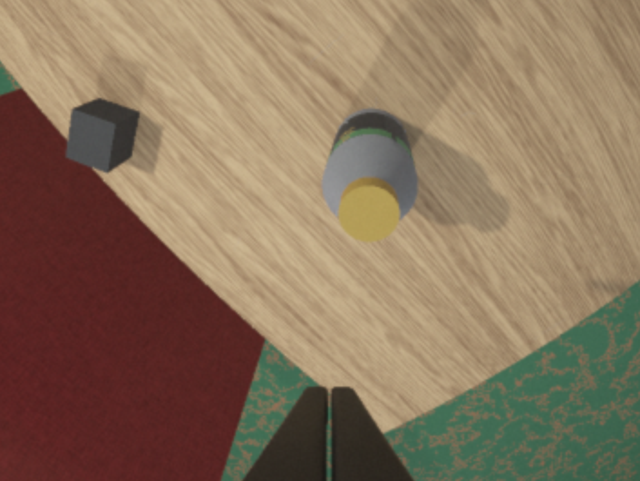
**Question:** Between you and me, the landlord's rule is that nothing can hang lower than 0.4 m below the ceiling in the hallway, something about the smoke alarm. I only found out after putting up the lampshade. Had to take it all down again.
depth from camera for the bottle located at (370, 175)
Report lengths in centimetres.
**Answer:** 23.4 cm

